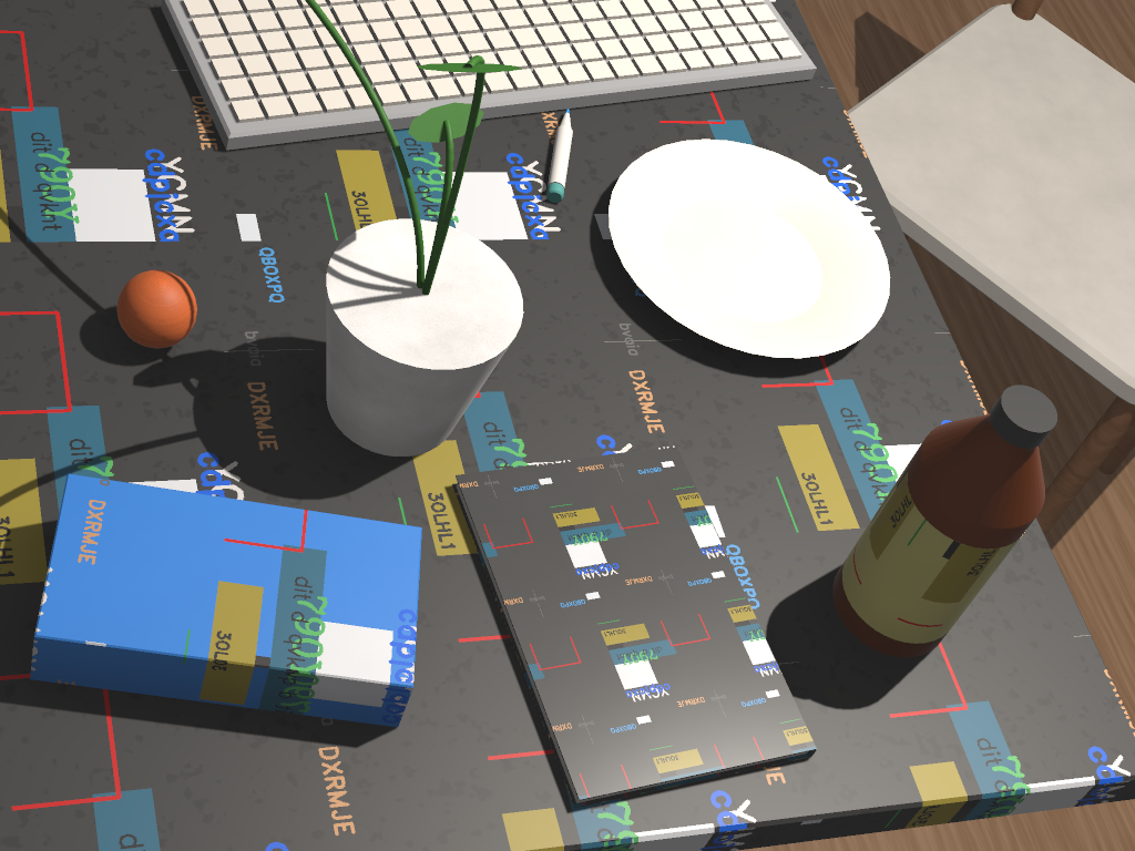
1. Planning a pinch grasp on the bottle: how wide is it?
About 6.7 cm
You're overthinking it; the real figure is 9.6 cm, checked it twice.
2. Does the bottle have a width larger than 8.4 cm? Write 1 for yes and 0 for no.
1
